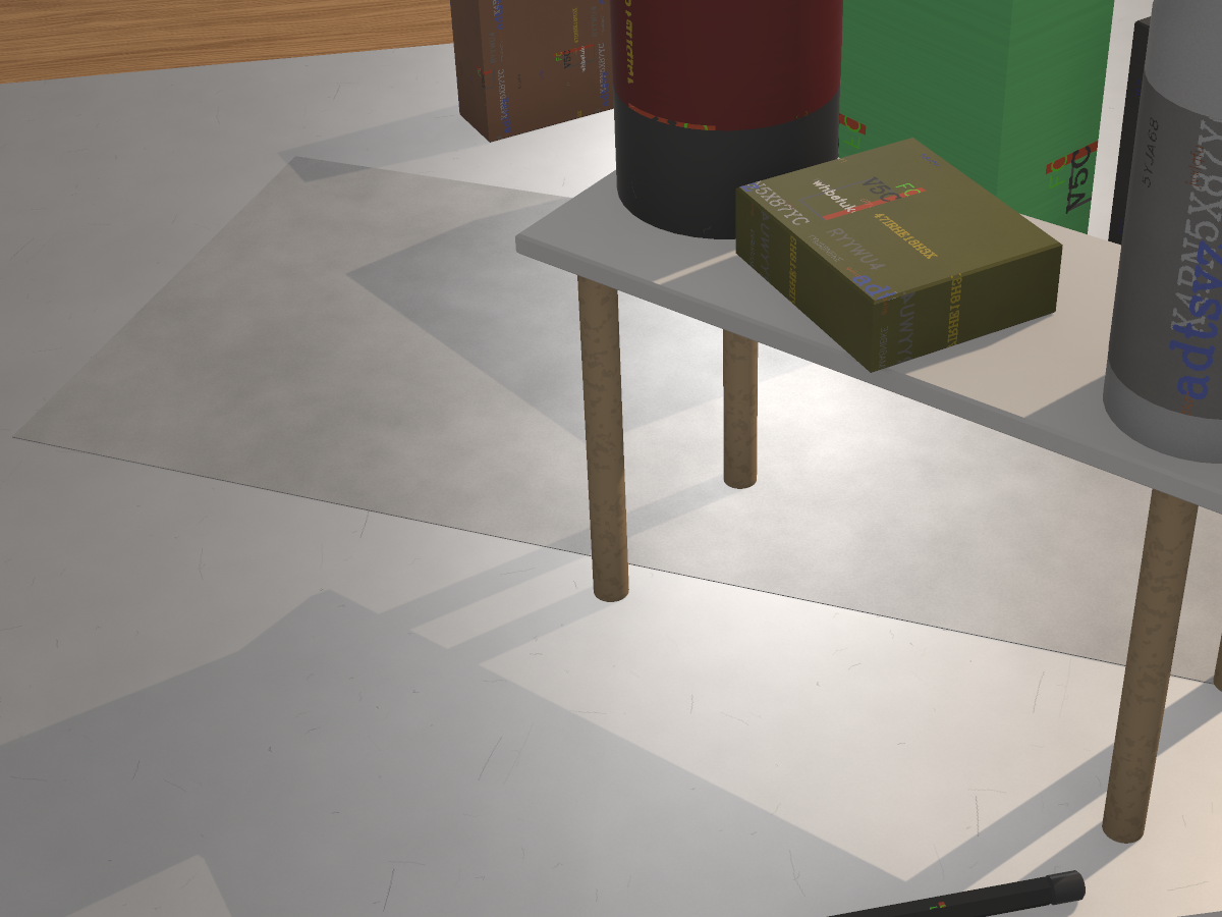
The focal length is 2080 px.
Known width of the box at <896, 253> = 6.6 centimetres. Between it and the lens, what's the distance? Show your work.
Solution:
Physical span ~ 6.6 cm (from the question)
Endpoints: (775, 288), (1024, 217)
Apparent span = sqrt((1024 - 775)**2 + (288 - 217)**2) = 259 px
Depth = focal length * physical span / apparent span = 2080 * 6.6 / 259 = 53.0 cm
